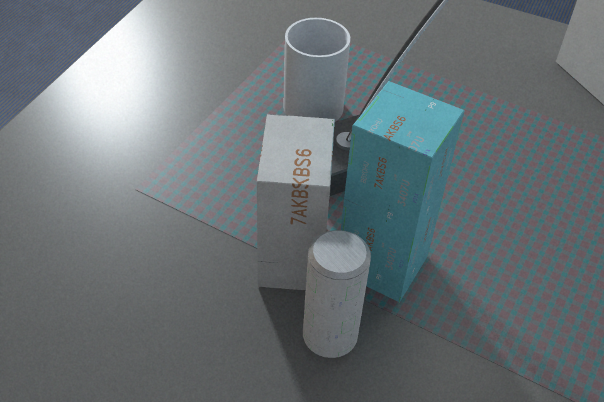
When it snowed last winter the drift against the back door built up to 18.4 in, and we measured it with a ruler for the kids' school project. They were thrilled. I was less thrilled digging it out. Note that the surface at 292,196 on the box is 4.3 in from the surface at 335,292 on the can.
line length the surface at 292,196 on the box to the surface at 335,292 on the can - 4.3 in.
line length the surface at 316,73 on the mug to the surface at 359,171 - 11 in.
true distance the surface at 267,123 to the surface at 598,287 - 17.7 in.
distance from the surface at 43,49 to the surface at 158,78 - 68.6 in.
